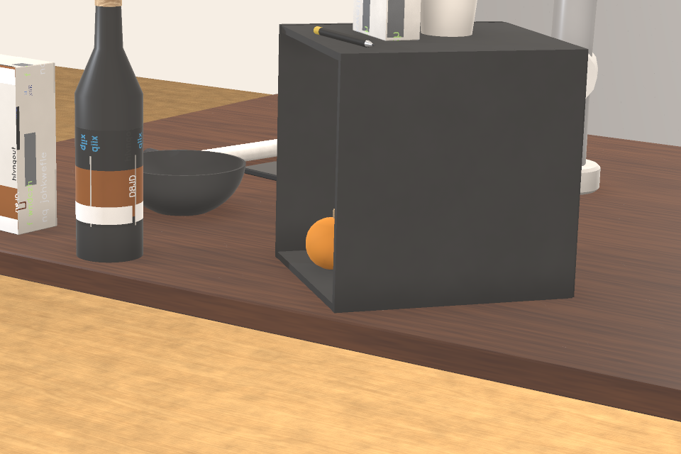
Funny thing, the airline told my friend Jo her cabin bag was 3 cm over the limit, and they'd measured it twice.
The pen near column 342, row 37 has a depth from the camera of 183 cm.
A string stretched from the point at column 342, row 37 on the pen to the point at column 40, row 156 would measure 46 cm.
